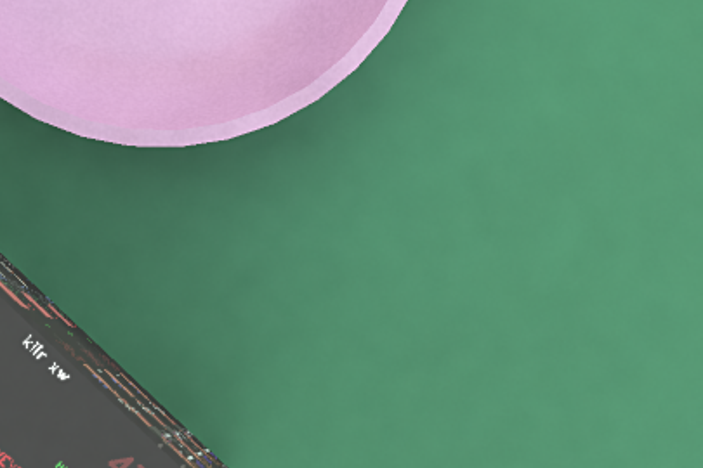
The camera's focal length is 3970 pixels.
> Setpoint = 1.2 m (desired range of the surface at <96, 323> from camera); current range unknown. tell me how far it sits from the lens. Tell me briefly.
Maybe 0.721 m.
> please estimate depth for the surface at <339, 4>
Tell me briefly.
0.714 m or so.
